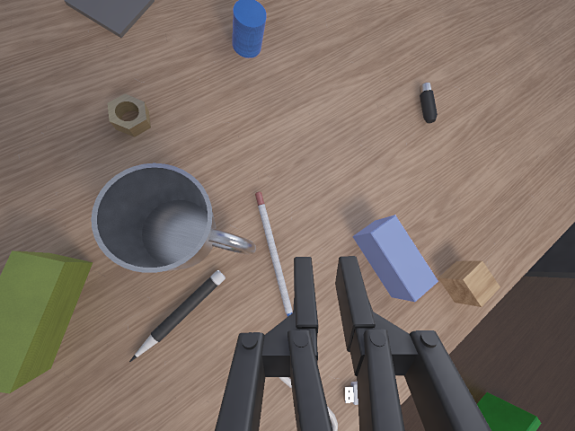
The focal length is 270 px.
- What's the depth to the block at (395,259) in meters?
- Its depth is about 0.268 m.
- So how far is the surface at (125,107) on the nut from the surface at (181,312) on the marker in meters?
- About 0.207 m.
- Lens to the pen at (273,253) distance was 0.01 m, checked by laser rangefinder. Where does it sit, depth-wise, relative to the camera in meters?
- Roughly 0.276 m. The 0.01 m figure must have the wrong number or unit.
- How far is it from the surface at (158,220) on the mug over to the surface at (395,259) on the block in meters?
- About 0.235 m apart.
